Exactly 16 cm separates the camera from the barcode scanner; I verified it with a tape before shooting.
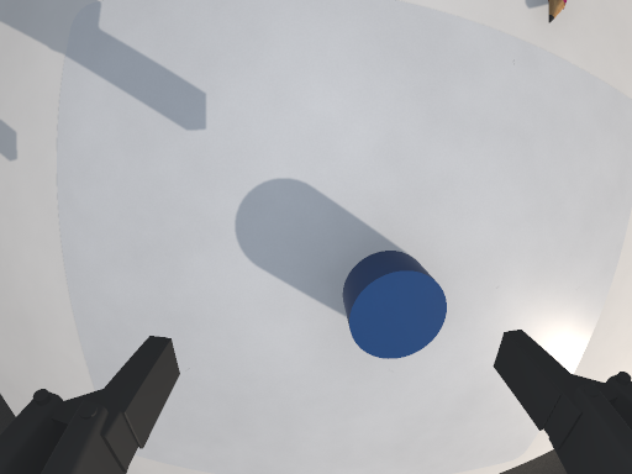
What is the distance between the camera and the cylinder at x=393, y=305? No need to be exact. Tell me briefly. Roughly 12 cm from the viewpoint.
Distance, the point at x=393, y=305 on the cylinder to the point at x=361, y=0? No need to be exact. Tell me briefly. Roughly 12 cm.
